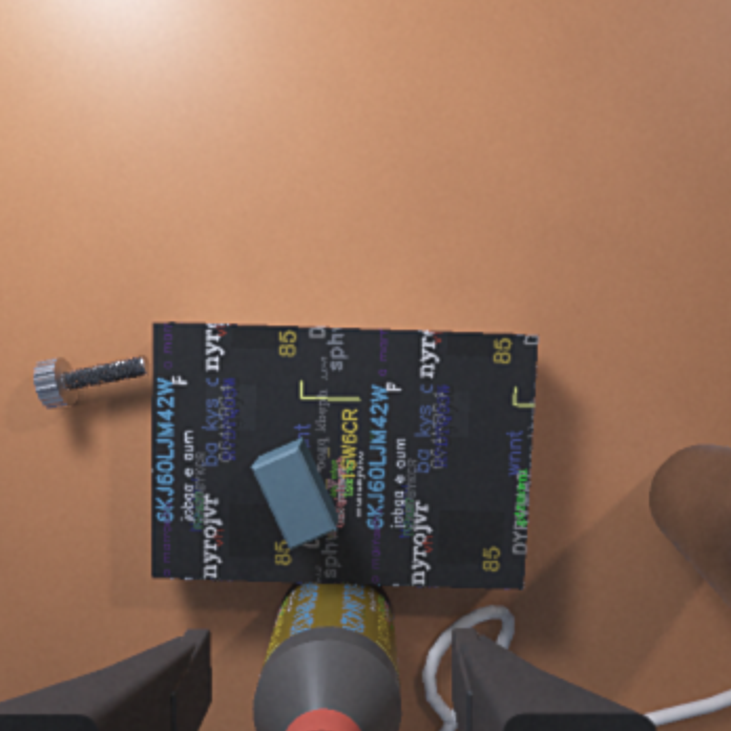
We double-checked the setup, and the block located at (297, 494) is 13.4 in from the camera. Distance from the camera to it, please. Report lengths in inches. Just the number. 13.4
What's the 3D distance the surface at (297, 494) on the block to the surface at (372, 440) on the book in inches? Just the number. 2
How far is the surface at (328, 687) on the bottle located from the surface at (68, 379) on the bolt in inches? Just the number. 8.3
